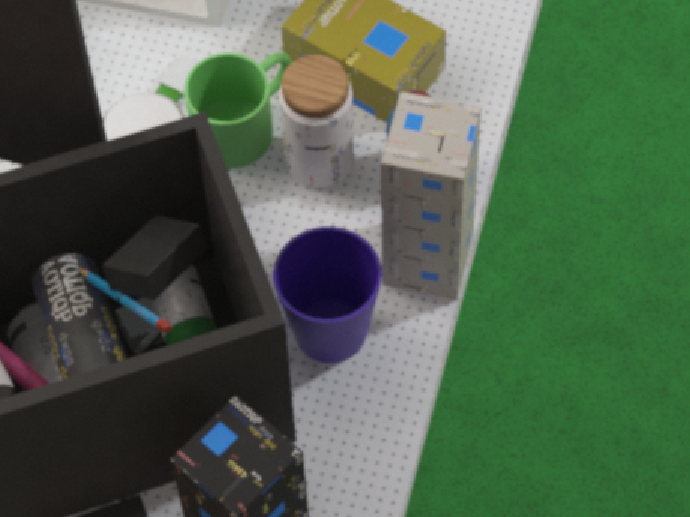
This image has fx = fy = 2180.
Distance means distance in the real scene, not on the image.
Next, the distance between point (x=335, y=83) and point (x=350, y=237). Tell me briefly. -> Just about 0.14 m.
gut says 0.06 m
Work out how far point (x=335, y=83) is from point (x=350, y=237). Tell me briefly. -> Just about 0.14 m.
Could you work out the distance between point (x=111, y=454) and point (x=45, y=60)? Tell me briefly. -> roughly 0.31 m
